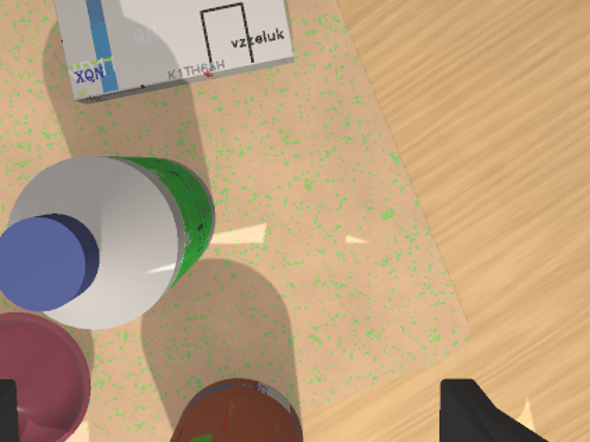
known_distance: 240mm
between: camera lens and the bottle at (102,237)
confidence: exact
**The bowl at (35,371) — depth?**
412mm

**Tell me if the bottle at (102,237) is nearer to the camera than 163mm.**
No

